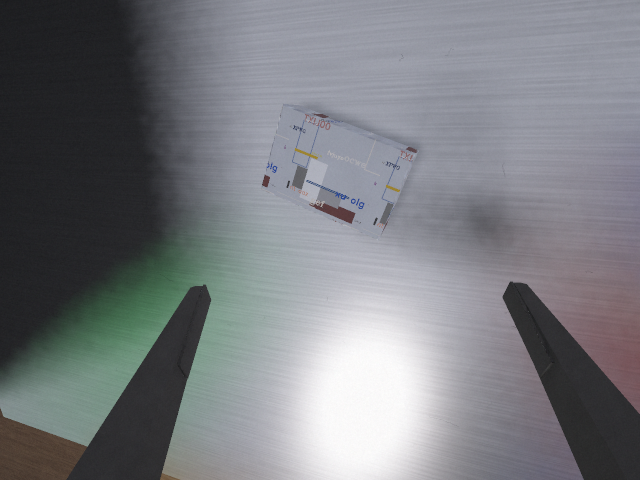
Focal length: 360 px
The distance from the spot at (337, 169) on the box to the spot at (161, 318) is 209 millimeters.
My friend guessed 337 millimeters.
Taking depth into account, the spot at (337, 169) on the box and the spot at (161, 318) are 209 millimeters apart.
